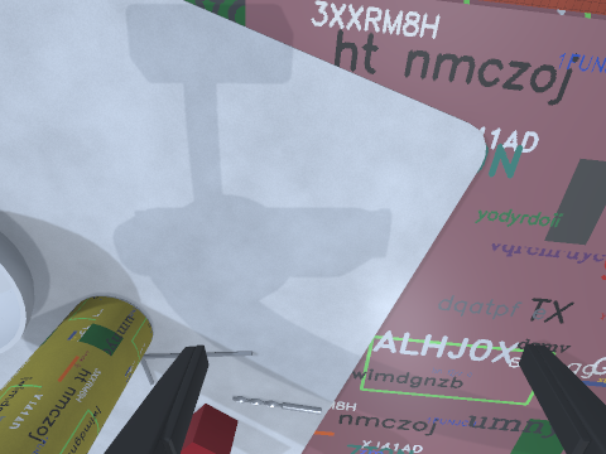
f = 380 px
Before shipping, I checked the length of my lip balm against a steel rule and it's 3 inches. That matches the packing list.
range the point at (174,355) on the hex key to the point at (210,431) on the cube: 3 inches
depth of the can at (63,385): 8 inches
